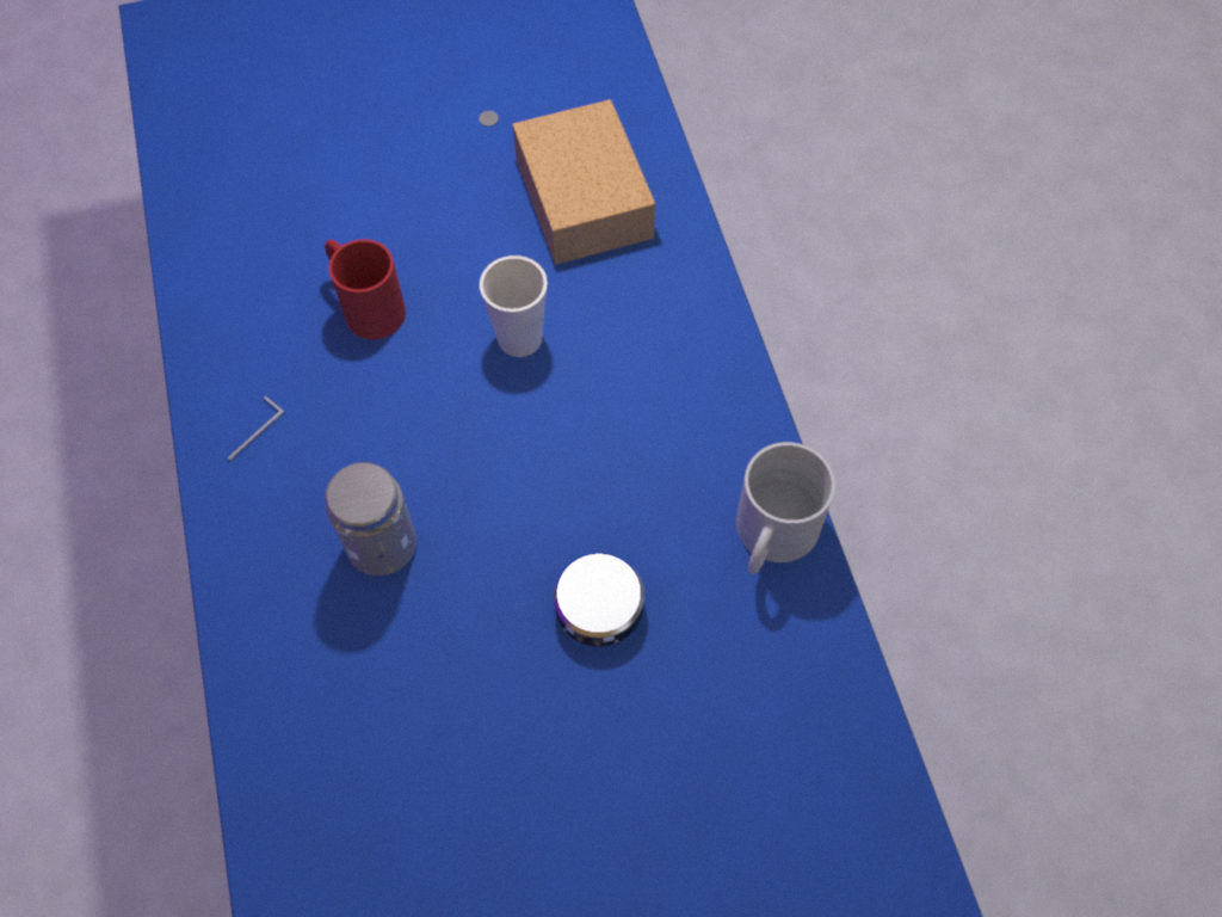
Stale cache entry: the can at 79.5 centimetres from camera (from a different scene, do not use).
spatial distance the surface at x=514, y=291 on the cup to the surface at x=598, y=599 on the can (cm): 34.8
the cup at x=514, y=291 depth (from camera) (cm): 131.8
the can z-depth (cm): 117.9
